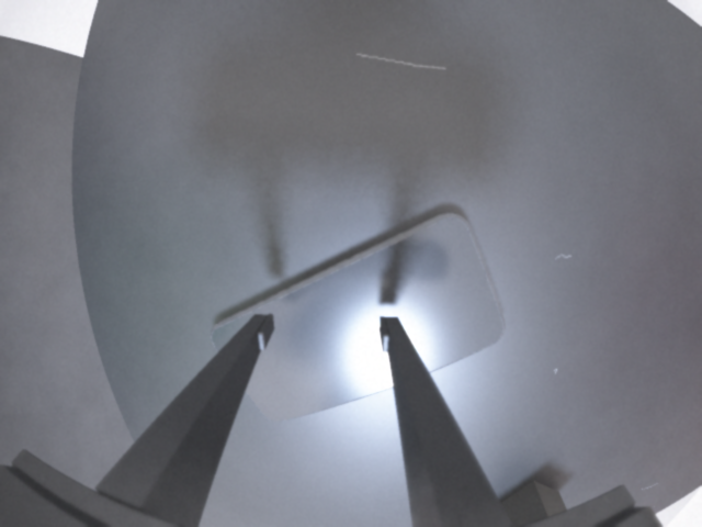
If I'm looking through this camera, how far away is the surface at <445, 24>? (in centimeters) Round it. 11
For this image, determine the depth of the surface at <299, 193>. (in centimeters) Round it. 14
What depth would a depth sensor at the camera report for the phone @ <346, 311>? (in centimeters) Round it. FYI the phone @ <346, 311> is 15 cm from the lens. 15
